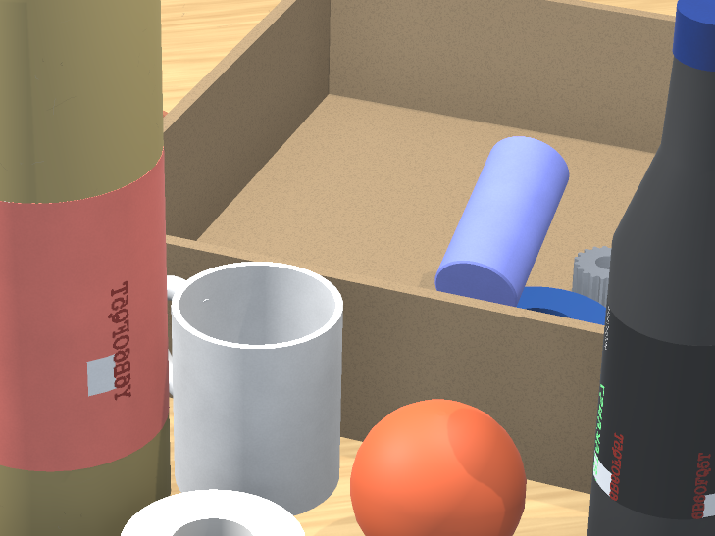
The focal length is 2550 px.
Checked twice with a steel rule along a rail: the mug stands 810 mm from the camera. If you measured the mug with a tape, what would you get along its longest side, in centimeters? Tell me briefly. It's 7.9 centimetres long.
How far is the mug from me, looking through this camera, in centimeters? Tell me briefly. Using the given value, 81 centimetres.
